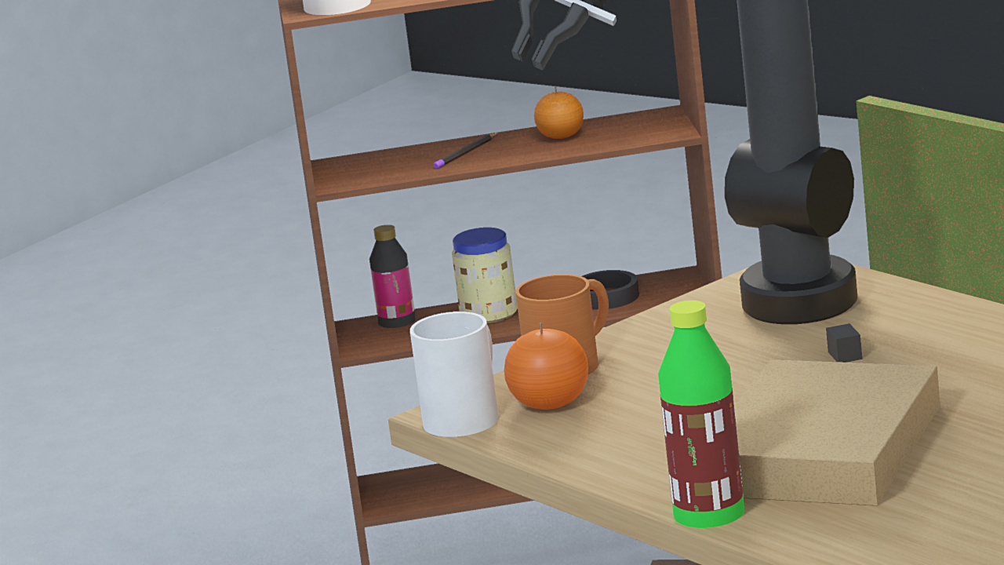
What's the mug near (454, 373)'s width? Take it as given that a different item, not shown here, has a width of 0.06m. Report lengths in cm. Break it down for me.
Distance ~ 285.9 cm
Edges: (416, 379), (492, 369)
Apparent span = sqrt((492 - 416)**2 + (379 - 369)**2) = 77 px
Focal length ~ 3080 px
Real span = distance * apparent span / focal length = 285.9 * 77 / 3080 = 7.1 cm
